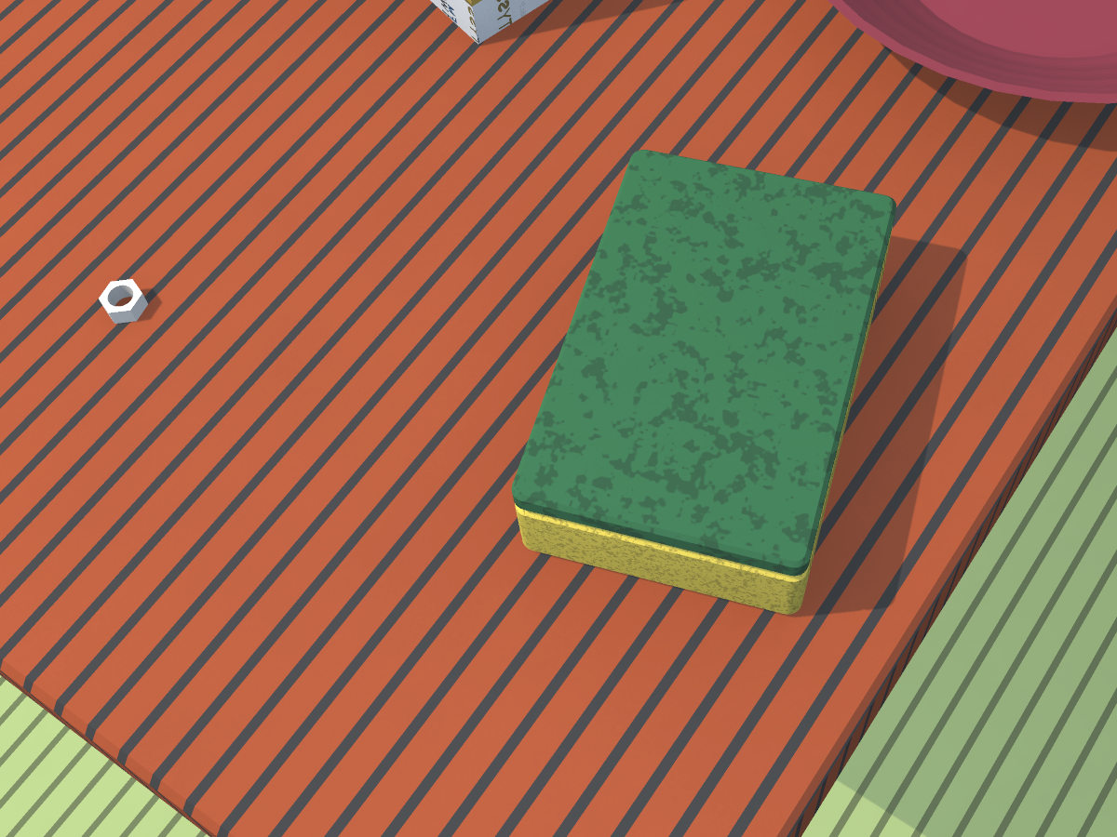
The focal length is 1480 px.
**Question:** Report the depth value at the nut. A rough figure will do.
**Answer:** Around 37 centimeters

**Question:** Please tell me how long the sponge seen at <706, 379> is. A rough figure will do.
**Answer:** Around 10 centimeters

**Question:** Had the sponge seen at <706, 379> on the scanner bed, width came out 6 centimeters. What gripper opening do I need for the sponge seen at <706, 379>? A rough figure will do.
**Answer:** 6 centimeters

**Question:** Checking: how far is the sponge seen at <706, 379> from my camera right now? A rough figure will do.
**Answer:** Around 30 centimeters

